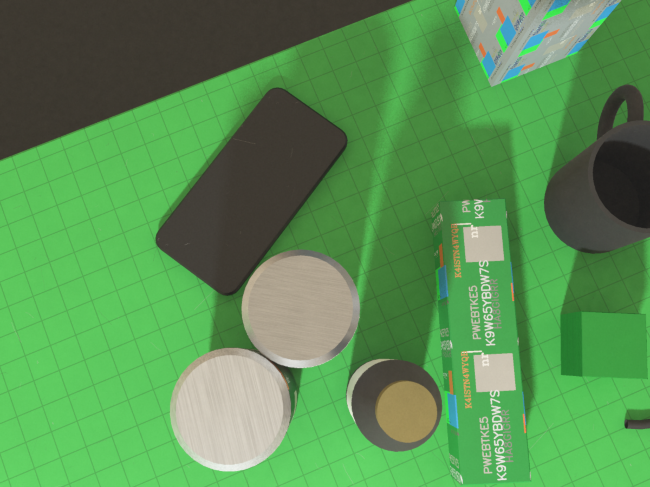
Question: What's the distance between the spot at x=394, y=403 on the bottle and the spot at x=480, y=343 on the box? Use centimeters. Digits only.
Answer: 13.5

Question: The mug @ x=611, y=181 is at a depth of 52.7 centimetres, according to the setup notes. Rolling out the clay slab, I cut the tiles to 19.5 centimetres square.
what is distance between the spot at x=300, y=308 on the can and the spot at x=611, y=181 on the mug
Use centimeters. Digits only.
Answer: 27.5

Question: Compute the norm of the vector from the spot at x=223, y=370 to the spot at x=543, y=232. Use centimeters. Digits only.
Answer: 26.8

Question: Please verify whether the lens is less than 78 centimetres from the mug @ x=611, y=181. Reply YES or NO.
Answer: YES

